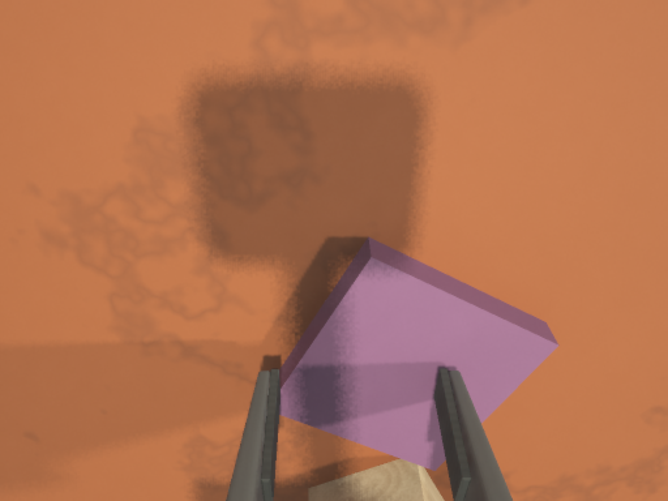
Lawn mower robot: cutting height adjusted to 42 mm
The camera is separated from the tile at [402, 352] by 142 mm.
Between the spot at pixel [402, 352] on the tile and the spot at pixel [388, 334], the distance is 7 mm.
